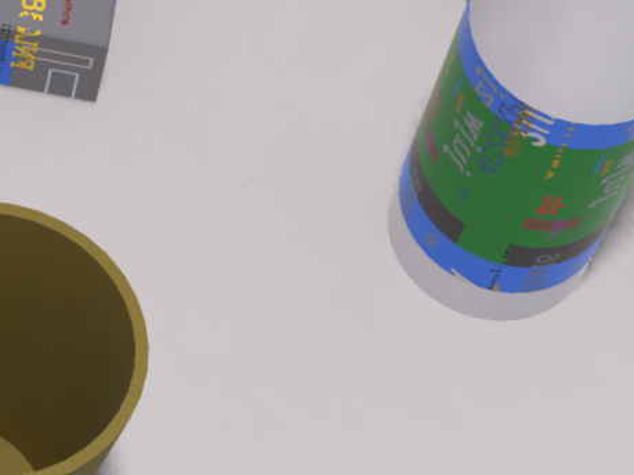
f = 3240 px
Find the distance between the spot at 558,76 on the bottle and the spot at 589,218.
6.7 centimetres
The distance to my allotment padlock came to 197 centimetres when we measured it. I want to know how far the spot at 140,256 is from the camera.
83.4 centimetres
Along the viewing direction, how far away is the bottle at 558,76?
74.9 centimetres
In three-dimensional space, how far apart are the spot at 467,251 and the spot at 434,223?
1.1 centimetres
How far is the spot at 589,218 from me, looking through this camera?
80.7 centimetres
